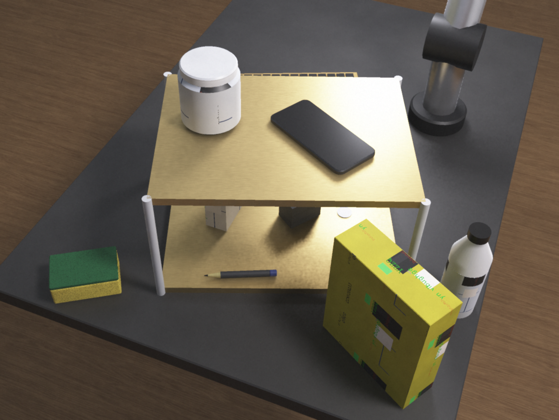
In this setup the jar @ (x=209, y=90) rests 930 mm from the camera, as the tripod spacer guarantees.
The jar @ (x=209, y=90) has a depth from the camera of 930 mm.
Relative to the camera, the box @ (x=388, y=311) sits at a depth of 842 mm.
